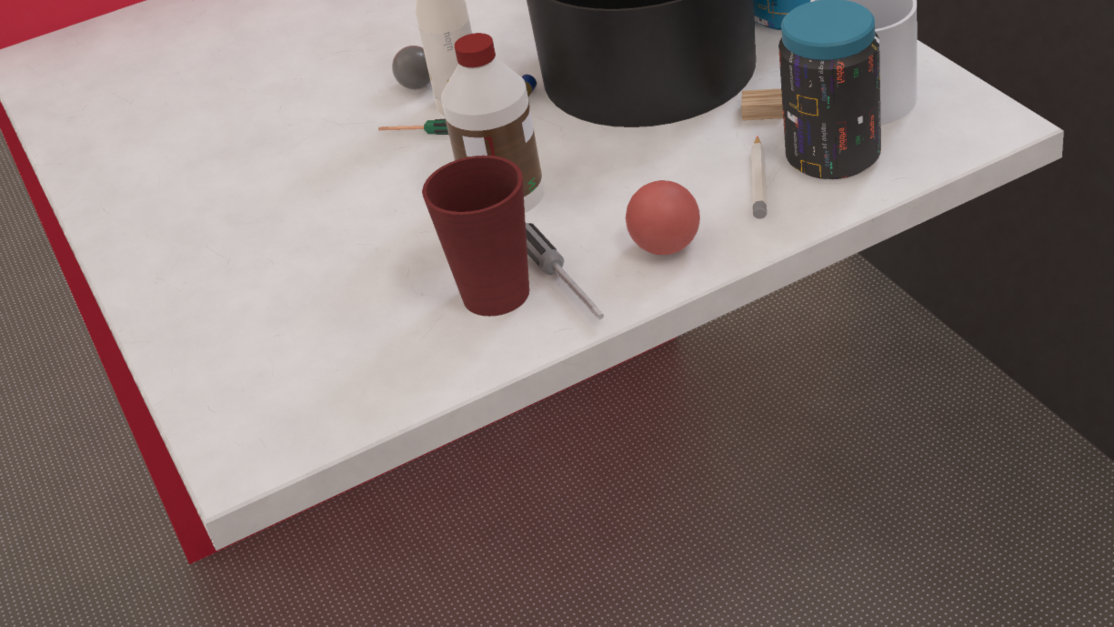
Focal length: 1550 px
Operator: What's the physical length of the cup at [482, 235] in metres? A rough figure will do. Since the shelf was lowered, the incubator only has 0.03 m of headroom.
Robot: 0.12
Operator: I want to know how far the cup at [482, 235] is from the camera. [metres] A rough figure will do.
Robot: 1.1
